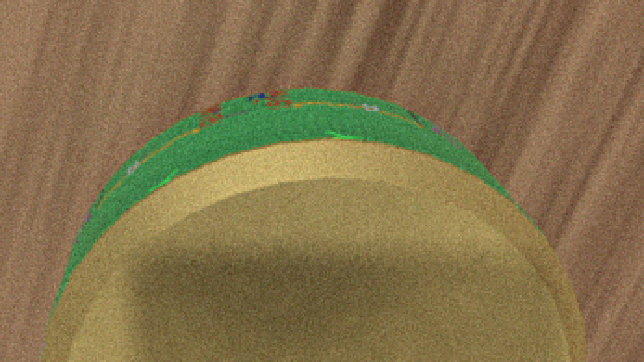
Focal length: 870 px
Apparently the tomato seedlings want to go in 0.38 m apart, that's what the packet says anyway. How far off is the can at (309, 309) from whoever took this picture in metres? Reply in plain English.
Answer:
0.125 m from the camera.
